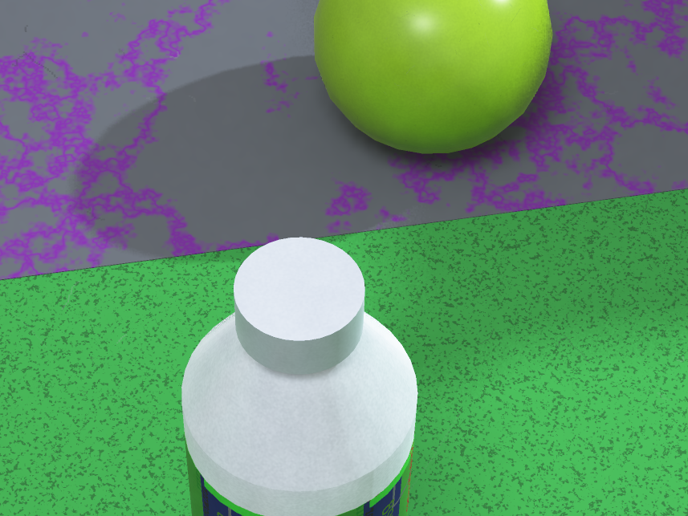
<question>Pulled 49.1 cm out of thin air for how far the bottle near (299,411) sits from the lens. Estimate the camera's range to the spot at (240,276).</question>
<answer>40.7 cm</answer>
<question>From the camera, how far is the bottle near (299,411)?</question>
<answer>41.1 cm</answer>
